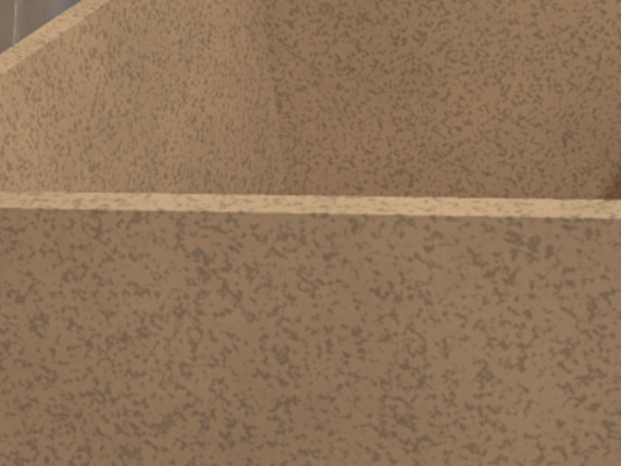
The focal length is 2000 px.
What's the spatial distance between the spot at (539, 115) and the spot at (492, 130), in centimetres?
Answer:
approx 1.8 cm
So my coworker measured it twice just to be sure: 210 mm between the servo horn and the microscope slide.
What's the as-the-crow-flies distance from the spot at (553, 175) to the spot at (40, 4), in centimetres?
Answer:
I get 22.6 cm.
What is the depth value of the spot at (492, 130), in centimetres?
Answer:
About 70.5 cm from the camera.
